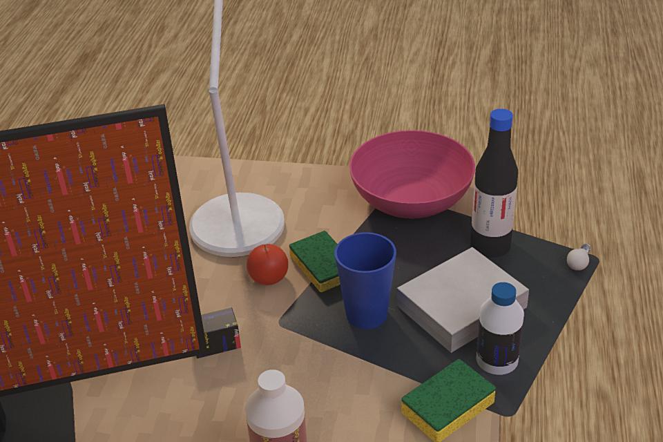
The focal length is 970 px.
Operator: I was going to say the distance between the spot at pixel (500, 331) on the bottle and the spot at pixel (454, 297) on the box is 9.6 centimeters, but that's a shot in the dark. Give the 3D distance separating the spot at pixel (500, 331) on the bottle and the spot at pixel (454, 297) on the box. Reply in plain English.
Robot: The spot at pixel (500, 331) on the bottle and the spot at pixel (454, 297) on the box are 12.6 centimeters apart.
